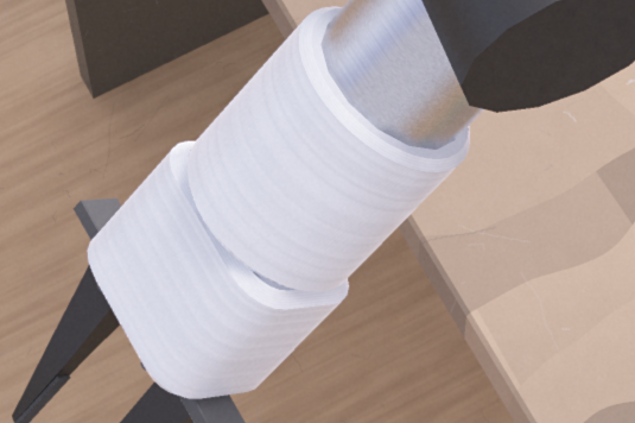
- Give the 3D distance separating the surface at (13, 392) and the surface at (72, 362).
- Between the surface at (13, 392) and the surface at (72, 362), the distance is 81.8 centimetres.
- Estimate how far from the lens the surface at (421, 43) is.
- The camera sees the surface at (421, 43) at a depth of 89.9 centimetres.
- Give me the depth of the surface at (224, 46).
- The camera is separated from the surface at (224, 46) by 195.6 centimetres.
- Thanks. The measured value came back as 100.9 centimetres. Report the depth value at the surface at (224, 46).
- The surface at (224, 46) is at a depth of 100.9 centimetres.
